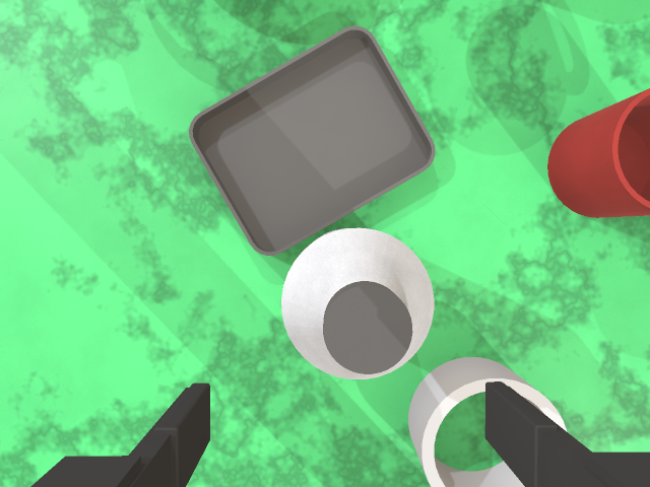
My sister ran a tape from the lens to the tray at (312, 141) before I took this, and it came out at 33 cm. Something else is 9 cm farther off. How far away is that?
42 cm
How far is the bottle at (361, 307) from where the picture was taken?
15.7 cm
